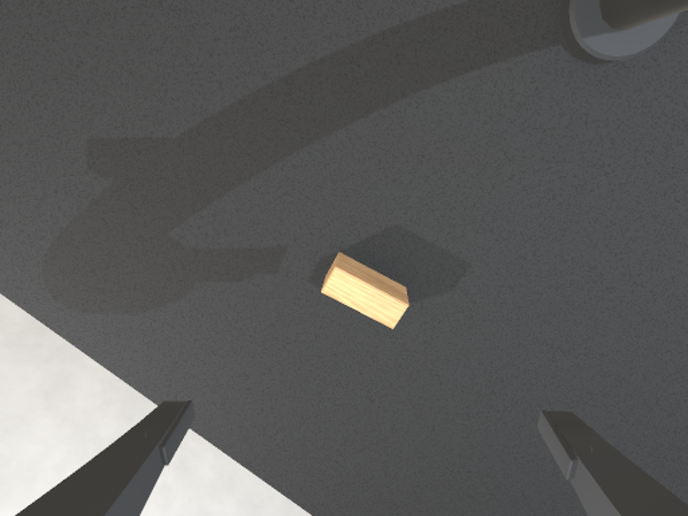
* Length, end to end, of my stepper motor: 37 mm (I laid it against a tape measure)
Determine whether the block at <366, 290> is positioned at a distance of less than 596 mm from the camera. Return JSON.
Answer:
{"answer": true}
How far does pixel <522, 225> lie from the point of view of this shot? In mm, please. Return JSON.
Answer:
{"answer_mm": 398}
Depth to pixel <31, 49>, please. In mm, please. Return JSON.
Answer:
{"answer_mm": 376}
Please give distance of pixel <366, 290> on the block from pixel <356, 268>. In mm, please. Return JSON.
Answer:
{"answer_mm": 31}
